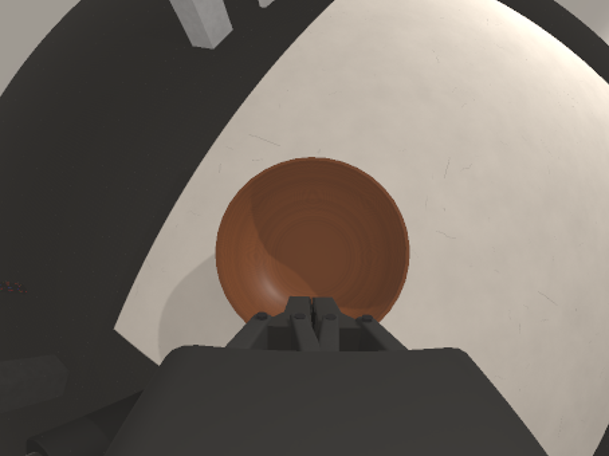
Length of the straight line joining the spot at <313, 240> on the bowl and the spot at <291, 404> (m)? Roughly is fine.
Approx. 0.22 metres
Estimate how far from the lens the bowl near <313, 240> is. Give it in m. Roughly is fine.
Approx. 0.27 metres
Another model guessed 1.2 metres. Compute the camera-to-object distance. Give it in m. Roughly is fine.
Approx. 0.27 metres
